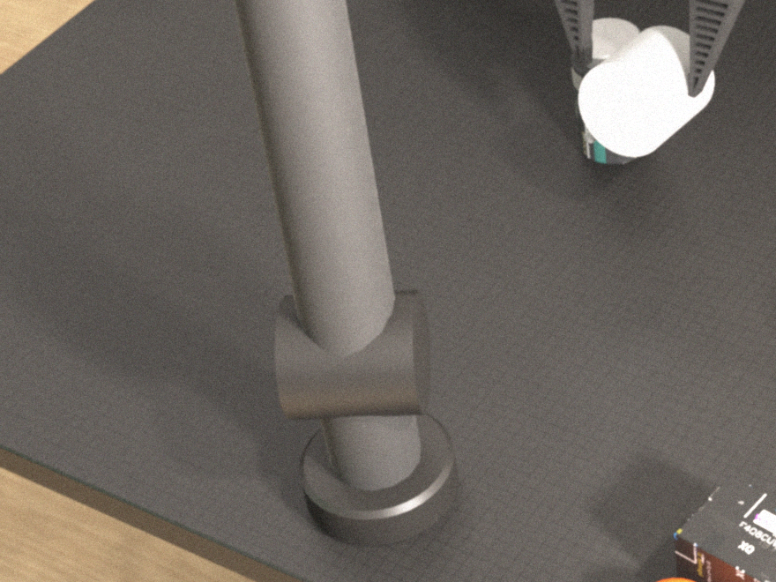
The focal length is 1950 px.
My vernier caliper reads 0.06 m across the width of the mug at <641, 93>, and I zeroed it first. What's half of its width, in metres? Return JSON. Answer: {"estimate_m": 0.03}
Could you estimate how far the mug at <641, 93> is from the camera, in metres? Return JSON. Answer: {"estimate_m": 1.18}
